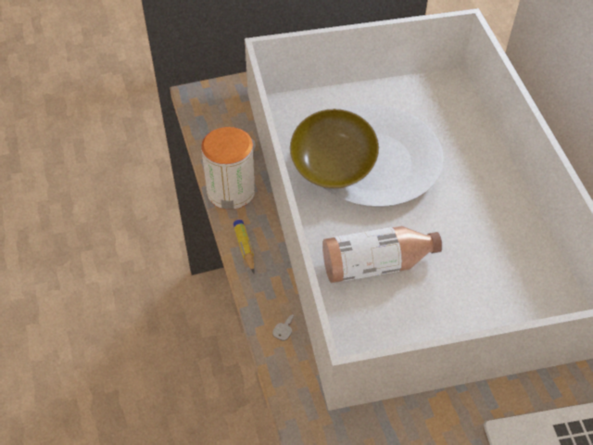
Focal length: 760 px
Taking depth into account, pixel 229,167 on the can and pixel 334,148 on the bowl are 0.19 meters apart.
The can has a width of 0.07 meters.
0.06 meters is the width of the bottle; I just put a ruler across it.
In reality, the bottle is 0.06 meters wide.
